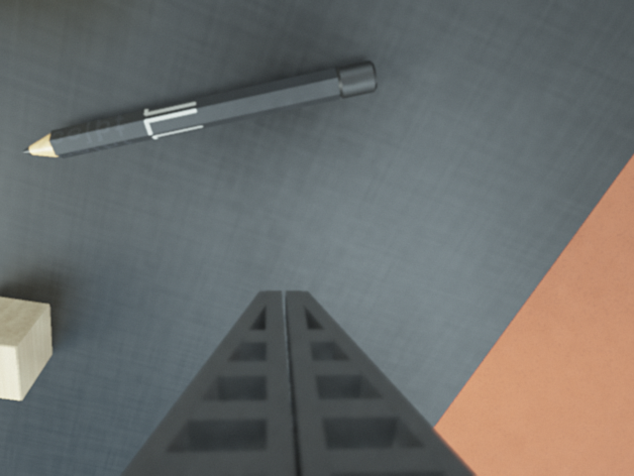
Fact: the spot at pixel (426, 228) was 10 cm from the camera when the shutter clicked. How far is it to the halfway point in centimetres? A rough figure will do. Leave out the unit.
5
